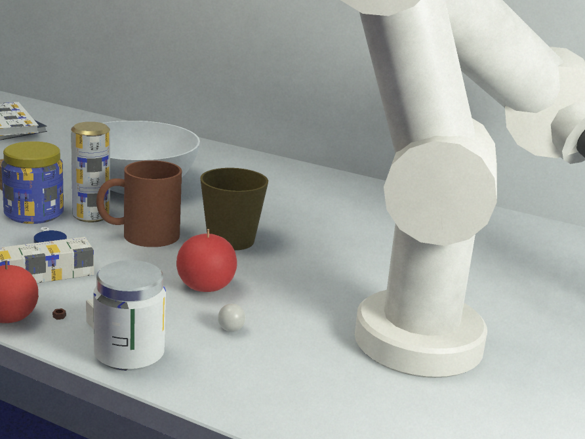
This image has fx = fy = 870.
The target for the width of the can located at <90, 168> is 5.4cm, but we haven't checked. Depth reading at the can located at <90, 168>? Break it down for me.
True span ≈ 5.2 cm
Edge pixels: (71, 171), (109, 171)
Apparent span = 109 − 71 = 38 px
Depth = focal length × true span / apparent span = 870 × 5.2 / 38 = 119.1 cm
